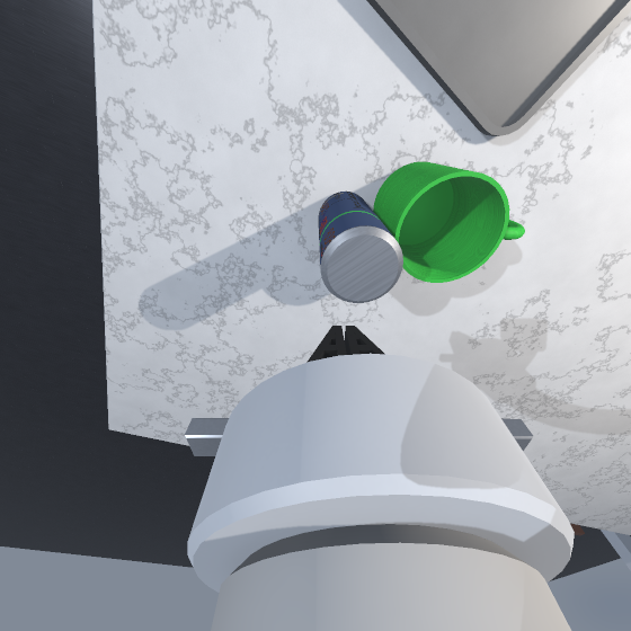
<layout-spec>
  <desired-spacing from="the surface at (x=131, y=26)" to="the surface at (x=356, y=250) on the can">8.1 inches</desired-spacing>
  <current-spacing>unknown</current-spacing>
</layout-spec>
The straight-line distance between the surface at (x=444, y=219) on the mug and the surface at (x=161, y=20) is 11.4 inches.
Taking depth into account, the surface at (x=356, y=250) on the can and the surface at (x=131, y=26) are 9.7 inches apart.
